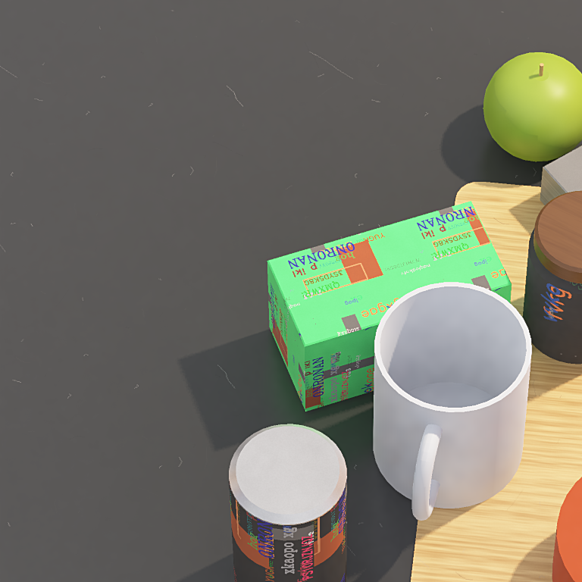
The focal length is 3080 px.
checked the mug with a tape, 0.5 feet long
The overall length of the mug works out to 0.5 feet.
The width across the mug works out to 0.3 feet.
